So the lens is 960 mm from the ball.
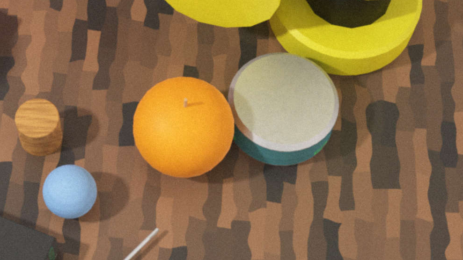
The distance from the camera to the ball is 960 mm.
